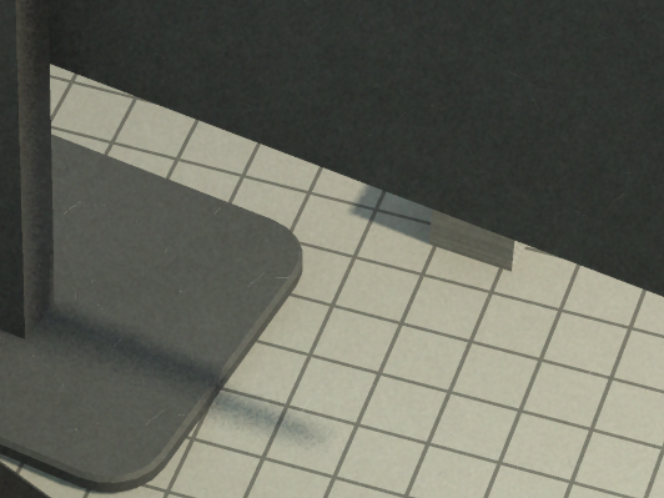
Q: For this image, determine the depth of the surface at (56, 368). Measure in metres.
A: 1.64 metres or so.
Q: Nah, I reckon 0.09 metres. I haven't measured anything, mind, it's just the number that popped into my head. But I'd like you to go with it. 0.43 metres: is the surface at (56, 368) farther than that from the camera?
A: Yes.
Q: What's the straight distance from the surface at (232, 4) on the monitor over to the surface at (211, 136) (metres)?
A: 0.26 metres
